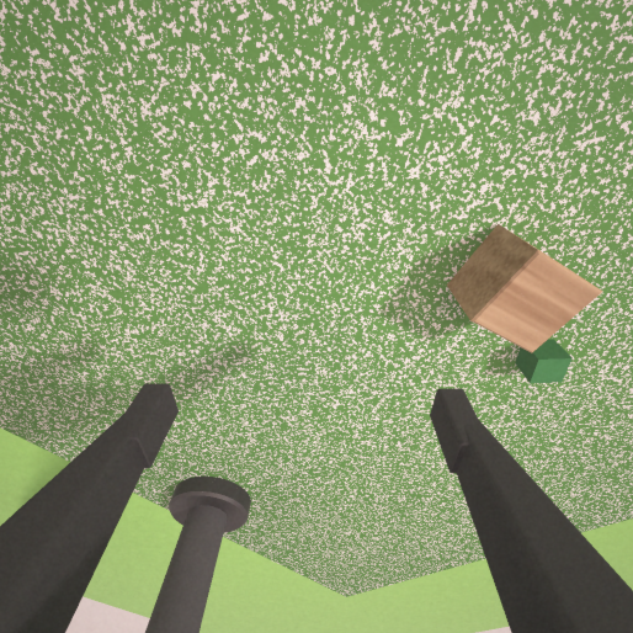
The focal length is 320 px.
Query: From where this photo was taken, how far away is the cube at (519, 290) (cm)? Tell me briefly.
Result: I'd say 16.8 centimeters.
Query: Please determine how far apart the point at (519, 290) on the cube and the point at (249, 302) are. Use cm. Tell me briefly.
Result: Looks like 16.9 centimeters.
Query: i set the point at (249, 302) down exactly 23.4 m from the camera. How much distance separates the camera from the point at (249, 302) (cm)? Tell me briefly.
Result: That 23.4 m doesn't fit this picture. I'd estimate 23.4 centimeters.
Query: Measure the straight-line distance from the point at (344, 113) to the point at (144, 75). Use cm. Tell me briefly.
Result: The distance is about 10.3 centimeters.
